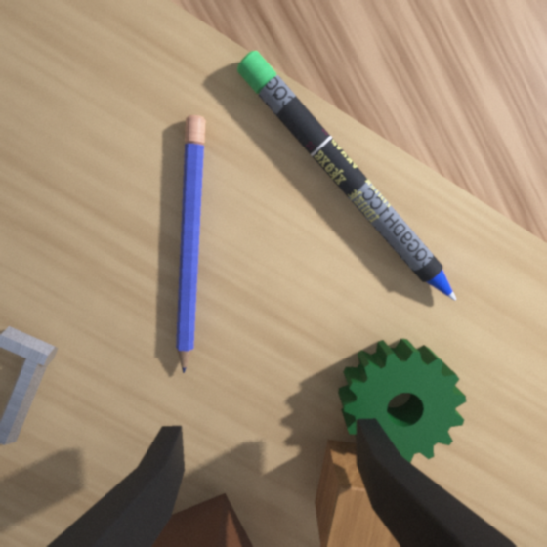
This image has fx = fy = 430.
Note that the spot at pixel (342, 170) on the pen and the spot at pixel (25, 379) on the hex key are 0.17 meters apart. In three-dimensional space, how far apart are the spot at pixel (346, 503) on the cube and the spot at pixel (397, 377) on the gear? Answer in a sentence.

A straight line from the spot at pixel (346, 503) on the cube to the spot at pixel (397, 377) on the gear would be 0.056 meters long.

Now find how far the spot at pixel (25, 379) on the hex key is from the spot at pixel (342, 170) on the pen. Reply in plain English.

Straight-line distance, the spot at pixel (342, 170) on the pen to the spot at pixel (25, 379) on the hex key: 0.17 meters.

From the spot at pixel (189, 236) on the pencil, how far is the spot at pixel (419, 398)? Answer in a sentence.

Measured point to point, the spot at pixel (189, 236) on the pencil and the spot at pixel (419, 398) are 0.125 meters apart.

